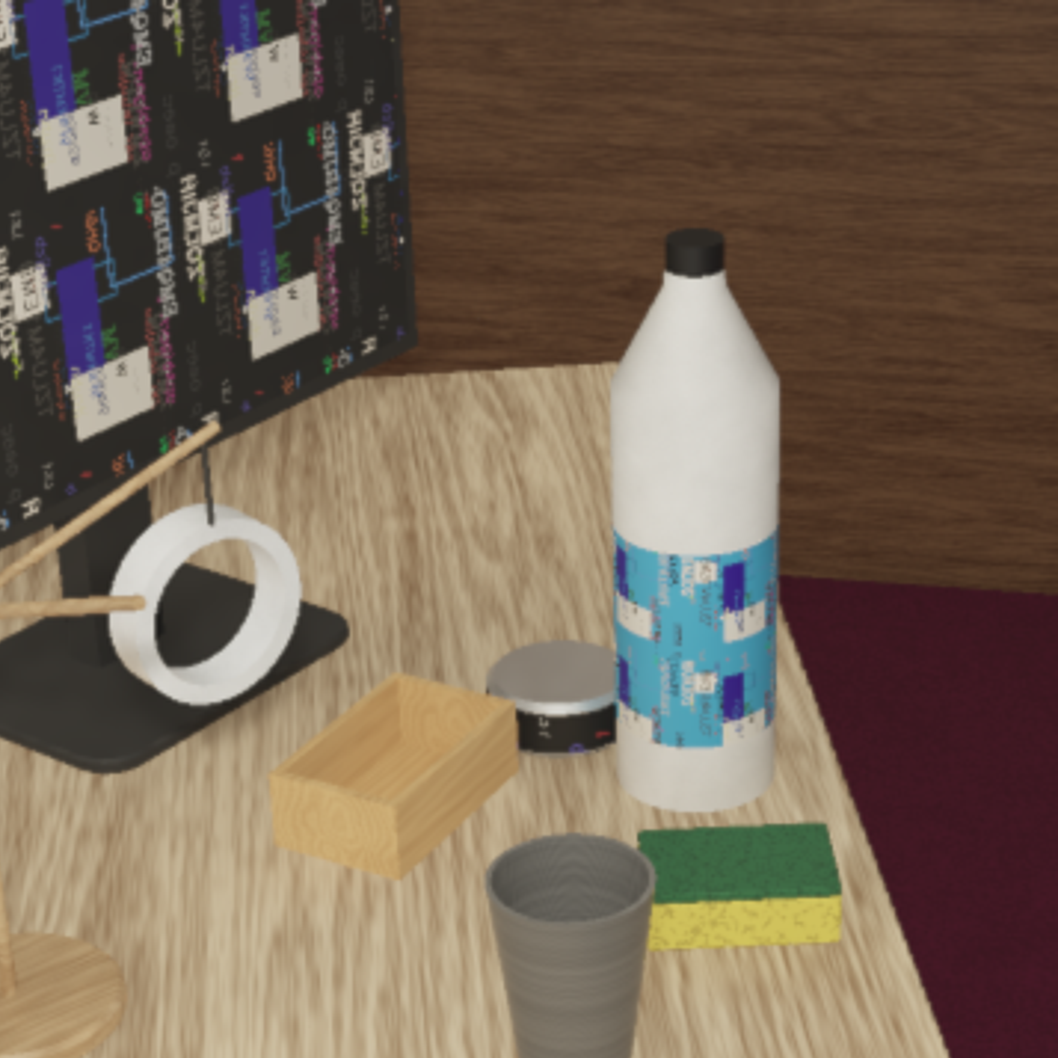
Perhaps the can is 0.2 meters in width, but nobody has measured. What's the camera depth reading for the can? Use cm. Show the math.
Physical span ~ 5.6 cm
Edges: (514, 699), (614, 699)
Span in the image = 614 - 514 = 100 px
Focal length ~ 2730 px
Depth = focal length * physical span / span in the image = 2730 * 5.6 / 100 = 152.9 cm
